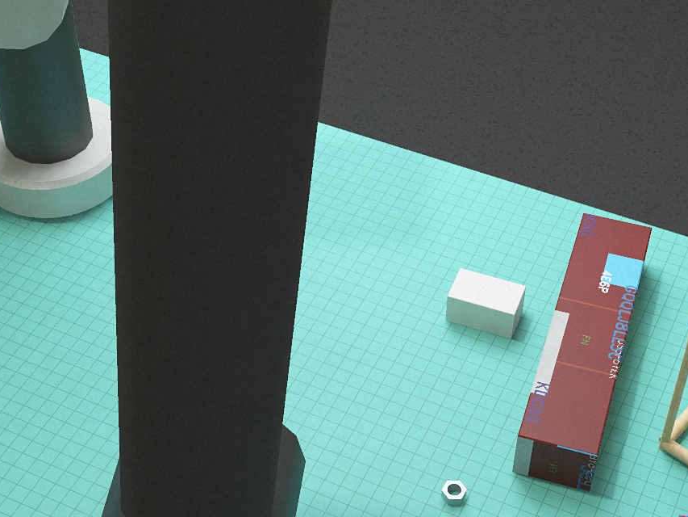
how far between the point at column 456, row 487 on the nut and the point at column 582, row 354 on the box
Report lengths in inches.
4.5 inches.

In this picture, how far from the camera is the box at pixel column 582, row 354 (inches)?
32.8 inches.

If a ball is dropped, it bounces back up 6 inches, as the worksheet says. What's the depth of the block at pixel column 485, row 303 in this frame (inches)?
34.6 inches.

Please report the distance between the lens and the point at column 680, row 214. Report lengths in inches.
75 inches.

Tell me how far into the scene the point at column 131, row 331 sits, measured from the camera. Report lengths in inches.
20.4 inches.

